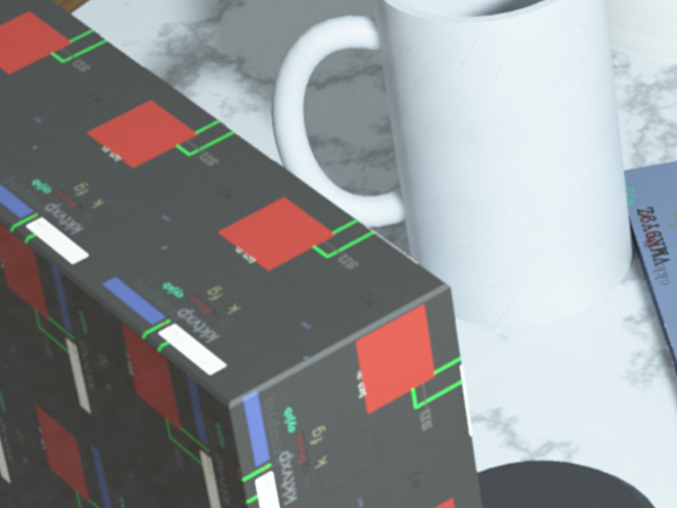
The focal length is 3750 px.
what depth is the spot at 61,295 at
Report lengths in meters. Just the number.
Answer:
0.783
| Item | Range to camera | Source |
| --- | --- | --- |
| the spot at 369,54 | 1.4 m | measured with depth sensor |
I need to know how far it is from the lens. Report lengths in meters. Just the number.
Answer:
1.4
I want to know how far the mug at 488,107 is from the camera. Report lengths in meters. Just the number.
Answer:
1.204
